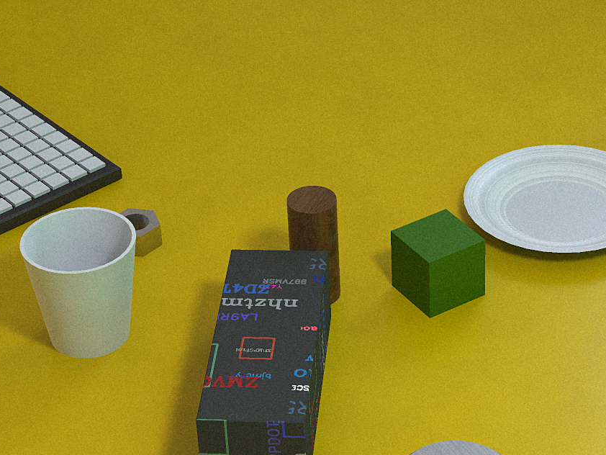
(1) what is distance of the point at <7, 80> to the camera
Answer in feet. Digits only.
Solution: 6.3
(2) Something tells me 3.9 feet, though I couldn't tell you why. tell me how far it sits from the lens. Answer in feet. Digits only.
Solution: 6.3
